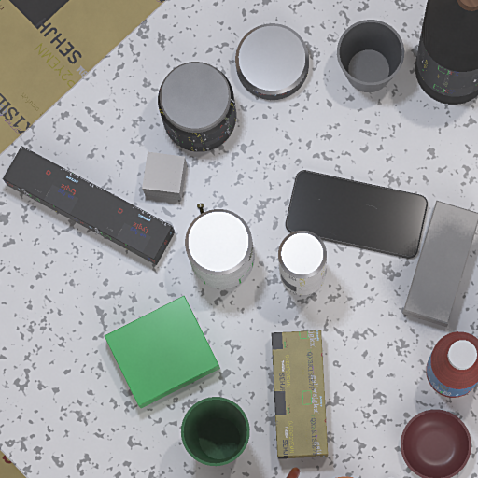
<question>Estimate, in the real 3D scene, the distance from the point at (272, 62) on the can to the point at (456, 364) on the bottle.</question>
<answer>Approximately 43 centimetres.</answer>
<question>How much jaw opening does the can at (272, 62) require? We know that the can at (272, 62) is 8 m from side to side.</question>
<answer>That 8 m doesn't fit this picture. I'd estimate 8 centimetres.</answer>
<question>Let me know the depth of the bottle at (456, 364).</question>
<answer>Approximately 224 centimetres.</answer>
